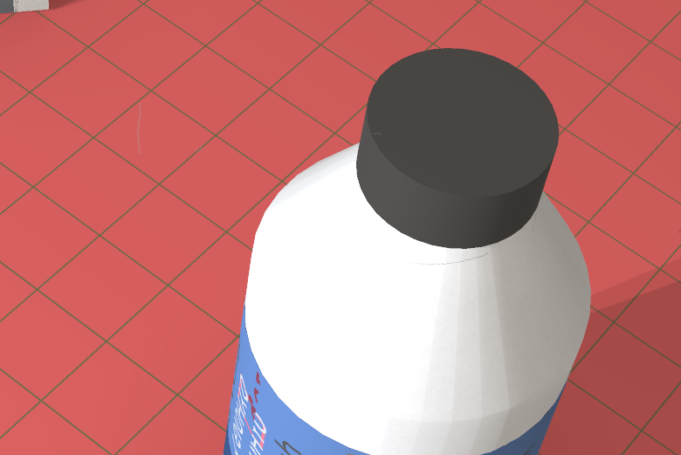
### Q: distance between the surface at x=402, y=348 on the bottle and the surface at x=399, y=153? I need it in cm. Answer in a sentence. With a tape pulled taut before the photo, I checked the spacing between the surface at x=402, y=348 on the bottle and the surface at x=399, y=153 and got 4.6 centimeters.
It comes to 4.6 centimeters.

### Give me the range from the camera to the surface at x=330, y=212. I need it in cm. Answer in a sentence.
The camera is 40.9 centimeters from the surface at x=330, y=212.

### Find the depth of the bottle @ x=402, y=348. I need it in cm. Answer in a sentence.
The depth is 40.3 centimeters.

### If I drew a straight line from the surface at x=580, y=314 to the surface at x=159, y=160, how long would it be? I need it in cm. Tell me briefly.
21.5 centimeters

